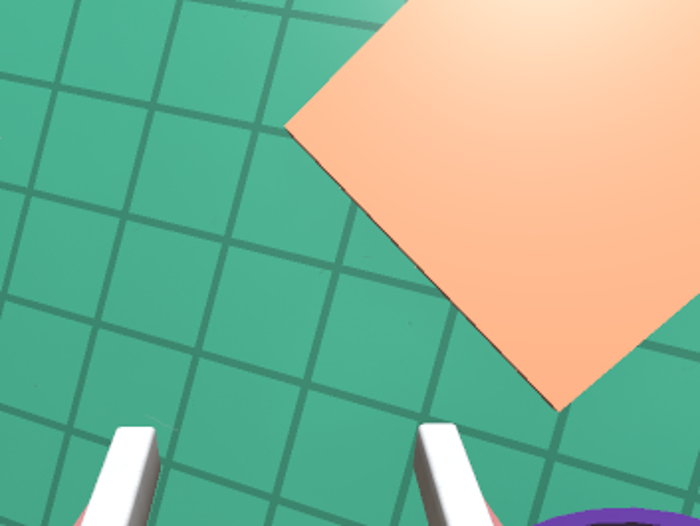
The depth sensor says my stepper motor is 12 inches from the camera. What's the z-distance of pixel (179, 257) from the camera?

7 inches

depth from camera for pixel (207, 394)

7 inches

